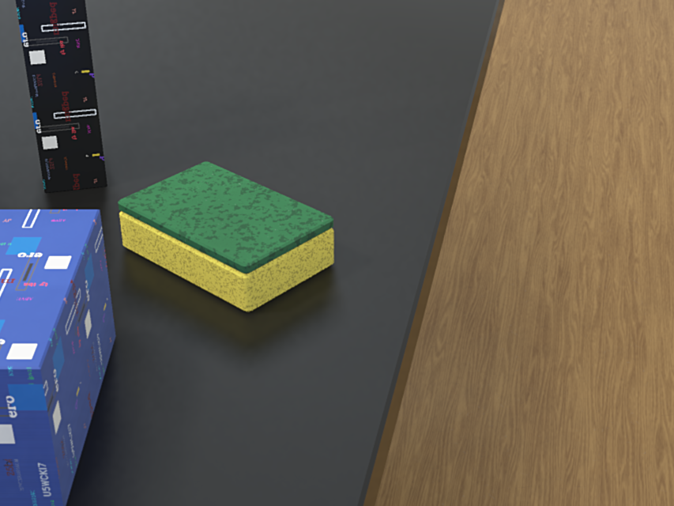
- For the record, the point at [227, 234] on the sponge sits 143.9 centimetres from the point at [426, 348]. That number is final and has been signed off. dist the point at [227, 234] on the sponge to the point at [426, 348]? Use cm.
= 143.9
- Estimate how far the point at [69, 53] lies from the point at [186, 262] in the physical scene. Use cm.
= 19.8
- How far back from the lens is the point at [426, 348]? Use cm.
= 223.2
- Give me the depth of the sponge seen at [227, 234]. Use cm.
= 82.6
